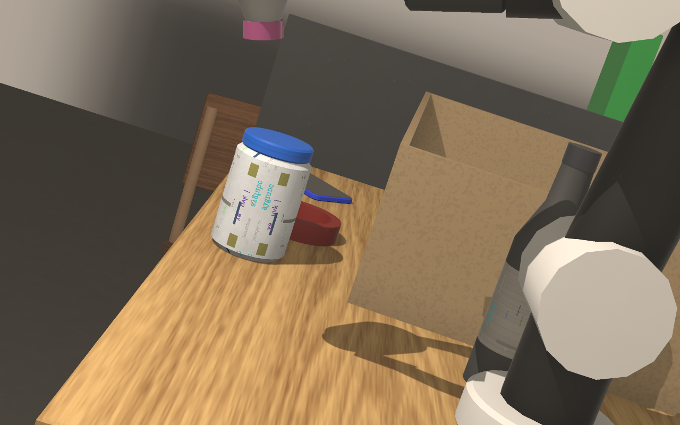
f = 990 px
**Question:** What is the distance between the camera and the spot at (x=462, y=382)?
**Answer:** Roughly 88.8 cm.

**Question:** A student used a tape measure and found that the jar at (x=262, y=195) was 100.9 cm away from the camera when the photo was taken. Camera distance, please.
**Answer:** 100.9 cm.

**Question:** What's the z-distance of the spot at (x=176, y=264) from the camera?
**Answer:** Roughly 94.9 cm.

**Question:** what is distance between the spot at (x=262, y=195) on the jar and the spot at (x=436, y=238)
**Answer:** Roughly 18.2 cm.

